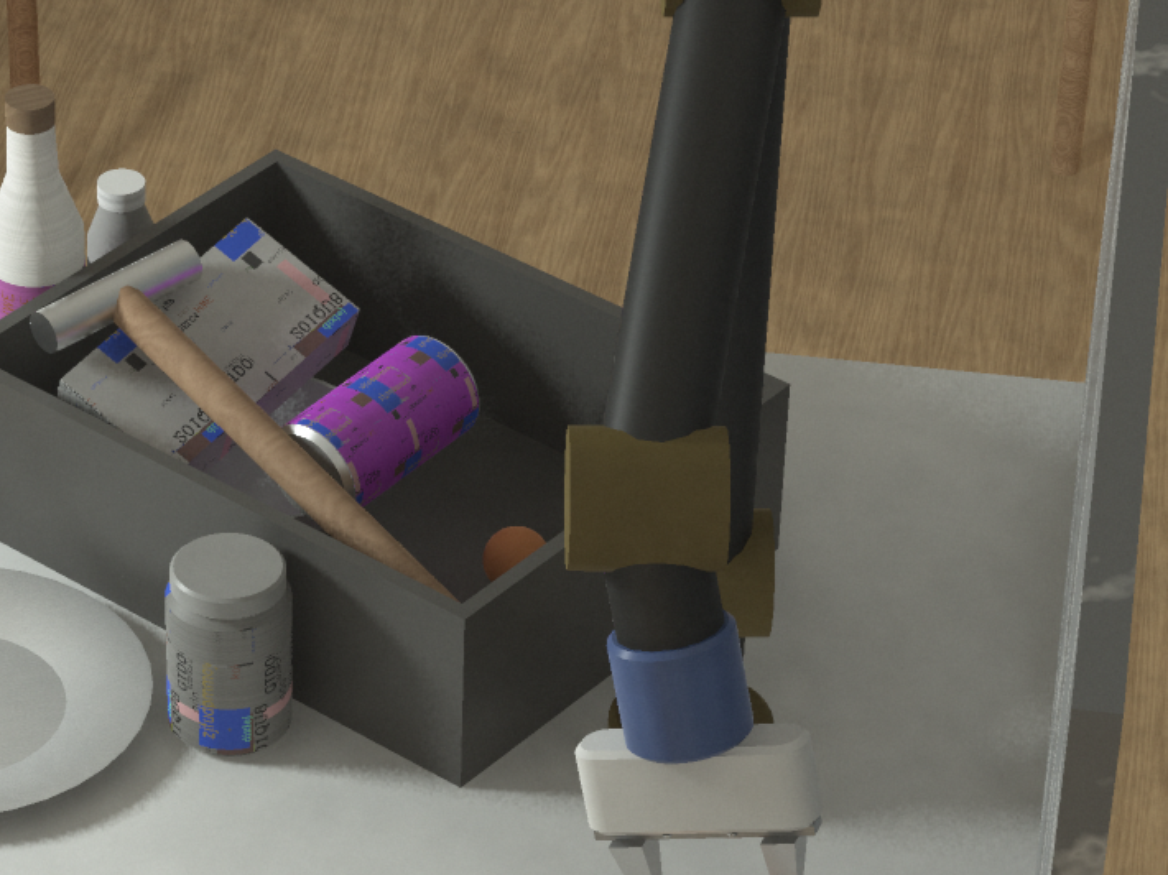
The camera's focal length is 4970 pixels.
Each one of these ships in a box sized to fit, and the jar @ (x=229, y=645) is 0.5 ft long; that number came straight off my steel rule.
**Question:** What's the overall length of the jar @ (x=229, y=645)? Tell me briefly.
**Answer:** The longest visible dimension of the jar @ (x=229, y=645) is 0.5 ft.

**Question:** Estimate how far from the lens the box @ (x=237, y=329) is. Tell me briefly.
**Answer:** The distance from the camera to the box @ (x=237, y=329) is 11.7 ft.

